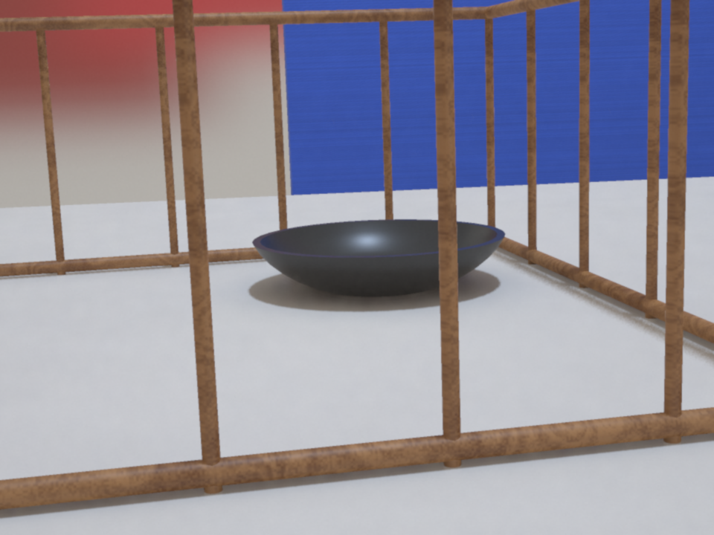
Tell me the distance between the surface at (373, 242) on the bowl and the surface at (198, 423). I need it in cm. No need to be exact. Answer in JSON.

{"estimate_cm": 20}

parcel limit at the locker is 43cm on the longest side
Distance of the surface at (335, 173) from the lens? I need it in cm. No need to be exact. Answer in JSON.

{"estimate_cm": 131}

